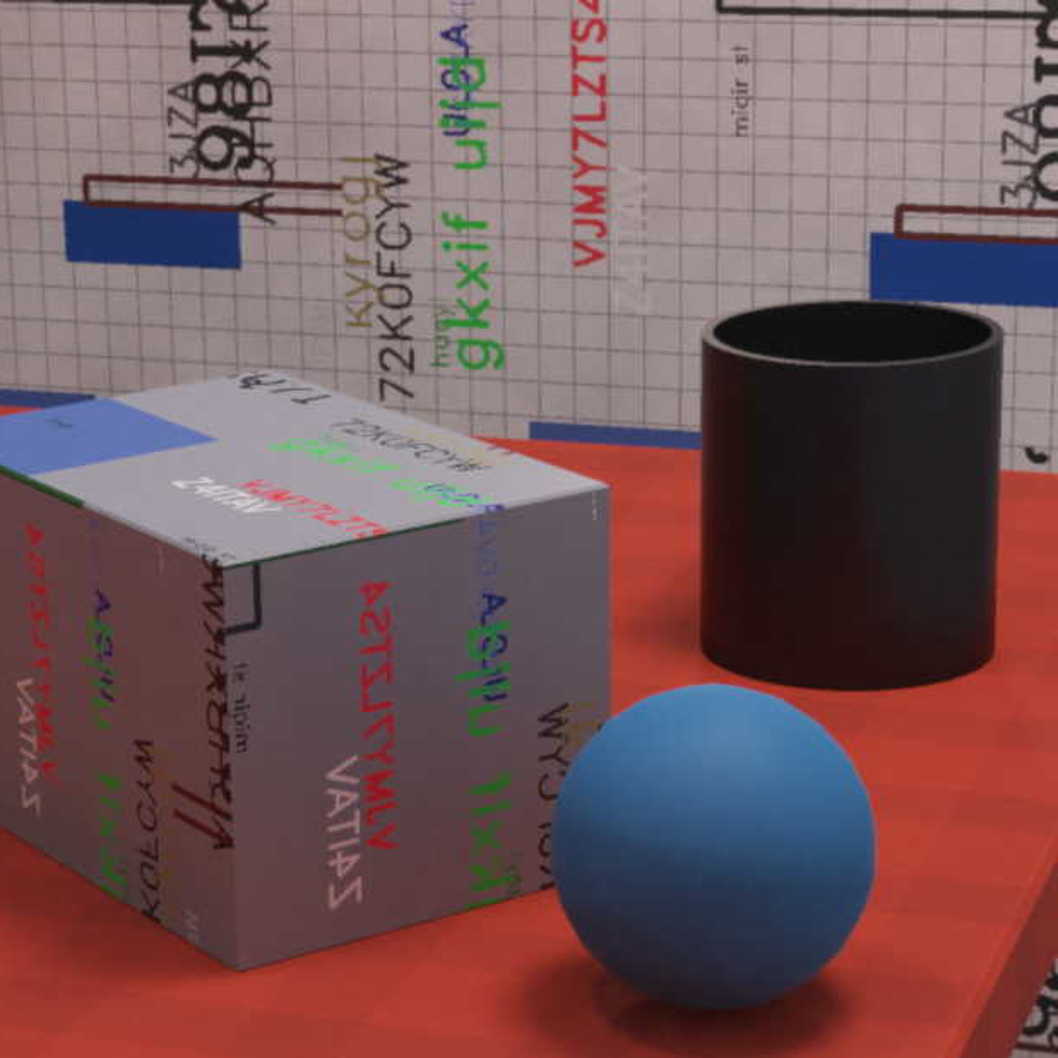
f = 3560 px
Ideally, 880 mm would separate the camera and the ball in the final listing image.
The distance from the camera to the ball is 701 mm.
